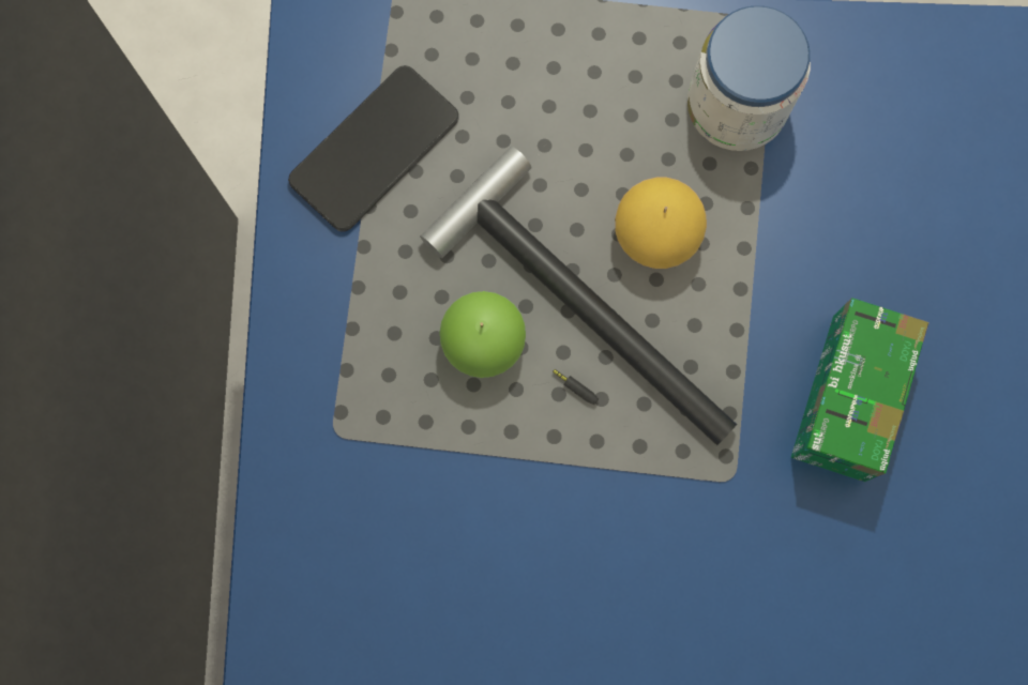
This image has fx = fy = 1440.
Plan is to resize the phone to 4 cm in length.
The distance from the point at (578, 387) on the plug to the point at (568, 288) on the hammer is 8 cm.
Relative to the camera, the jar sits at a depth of 114 cm.
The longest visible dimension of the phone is 15 cm.
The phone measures 7 cm across.
